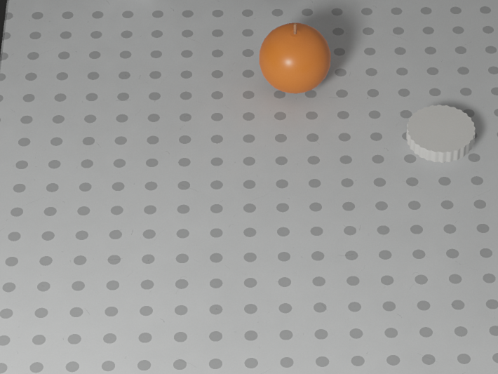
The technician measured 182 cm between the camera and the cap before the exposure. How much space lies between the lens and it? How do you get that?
Depth ≈ 182.0 cm, as given
There's nothing to calculate: the depth is 182.0 cm.
